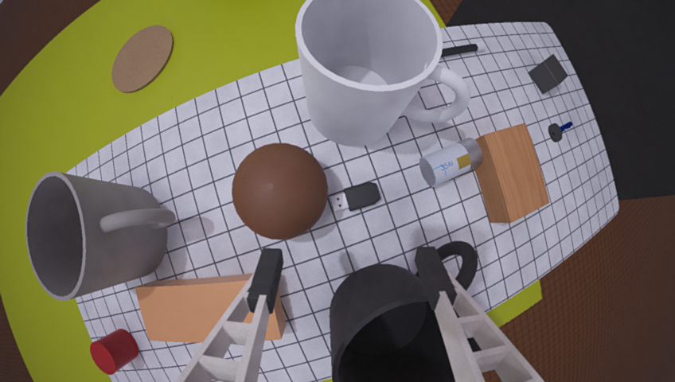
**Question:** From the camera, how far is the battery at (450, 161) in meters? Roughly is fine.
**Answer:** approx. 0.2 meters

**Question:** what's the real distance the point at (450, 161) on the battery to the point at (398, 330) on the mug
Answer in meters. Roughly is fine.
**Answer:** approx. 0.15 meters

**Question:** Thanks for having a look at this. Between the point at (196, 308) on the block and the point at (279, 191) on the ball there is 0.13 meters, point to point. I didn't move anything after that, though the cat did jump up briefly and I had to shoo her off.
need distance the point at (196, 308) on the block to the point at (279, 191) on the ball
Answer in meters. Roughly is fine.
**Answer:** 0.13 meters

